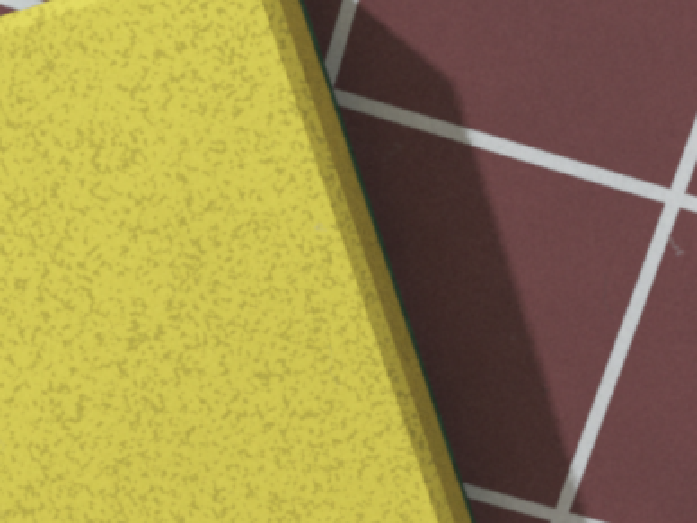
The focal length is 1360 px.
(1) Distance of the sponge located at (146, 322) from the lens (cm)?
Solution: 19.2cm
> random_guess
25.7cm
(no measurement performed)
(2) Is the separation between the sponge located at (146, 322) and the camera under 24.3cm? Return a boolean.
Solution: true
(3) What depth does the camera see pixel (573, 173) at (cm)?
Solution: 21.4cm
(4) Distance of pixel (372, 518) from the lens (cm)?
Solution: 19.9cm
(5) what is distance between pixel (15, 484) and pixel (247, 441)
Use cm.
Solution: 3.4cm
